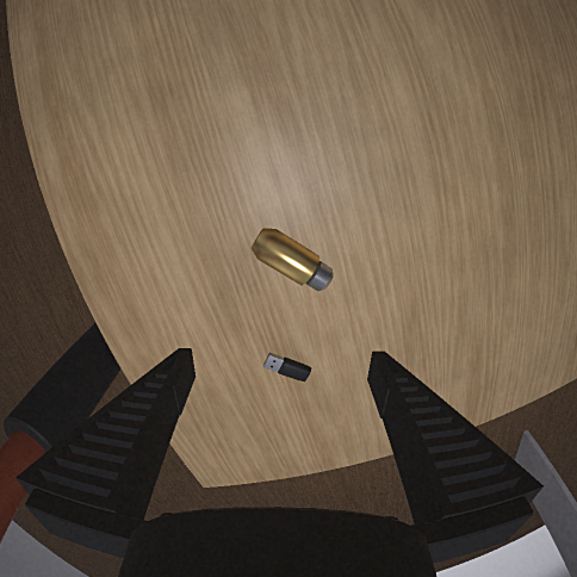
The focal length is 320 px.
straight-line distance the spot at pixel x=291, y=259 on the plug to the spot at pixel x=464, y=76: 17.8cm.
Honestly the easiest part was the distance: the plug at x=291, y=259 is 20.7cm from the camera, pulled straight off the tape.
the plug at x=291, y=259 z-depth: 20.7cm.
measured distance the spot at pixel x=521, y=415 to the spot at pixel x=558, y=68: 221.9cm.
